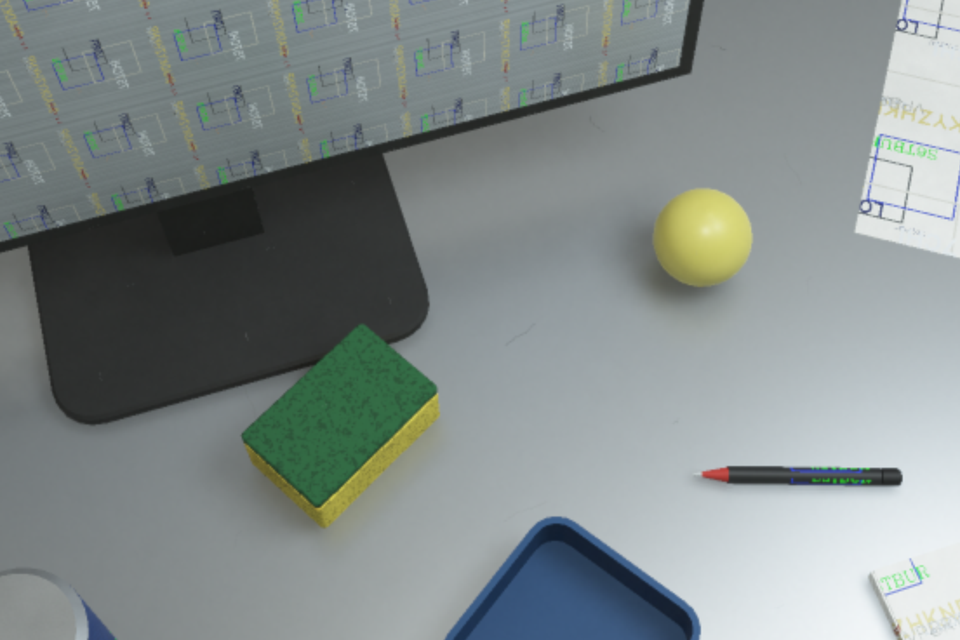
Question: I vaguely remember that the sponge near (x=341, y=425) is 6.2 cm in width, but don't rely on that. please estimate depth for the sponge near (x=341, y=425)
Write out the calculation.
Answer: Real size ~ 6.7 cm
Endpoints: (300, 379), (386, 467)
Size in pixels = sqrt((386 - 300)**2 + (467 - 379)**2) = 123 px
Focal length ~ 1420 px
Distance from the camera = focal length * real size / size in pixels = 1420 * 6.7 / 123 = 77.3 cm
